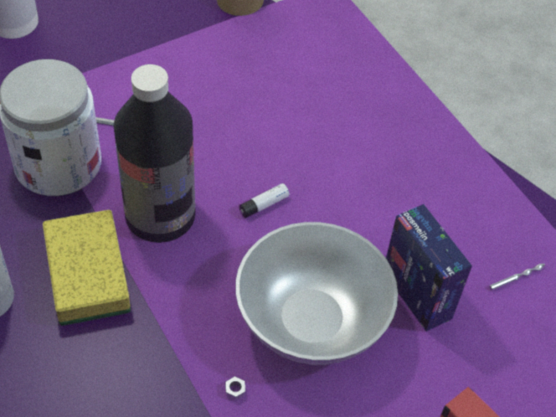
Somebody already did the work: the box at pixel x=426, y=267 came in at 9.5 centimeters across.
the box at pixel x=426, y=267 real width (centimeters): 9.5
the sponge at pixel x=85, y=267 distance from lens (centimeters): 90.6
